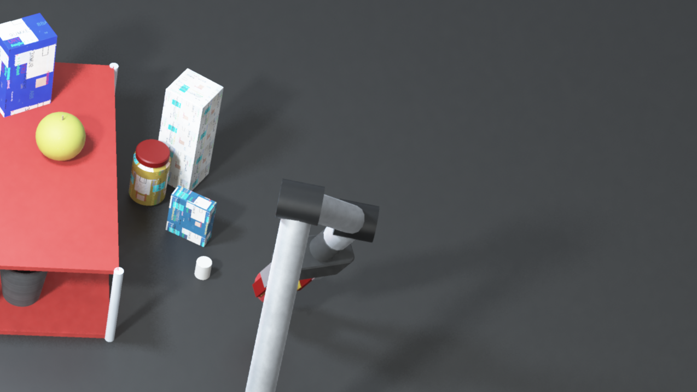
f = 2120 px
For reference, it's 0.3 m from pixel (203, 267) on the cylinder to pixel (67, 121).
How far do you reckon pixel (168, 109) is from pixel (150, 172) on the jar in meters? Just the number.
0.1

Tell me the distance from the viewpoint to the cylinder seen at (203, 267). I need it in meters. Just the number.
3.13

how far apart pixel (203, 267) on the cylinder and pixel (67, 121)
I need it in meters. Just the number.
0.3

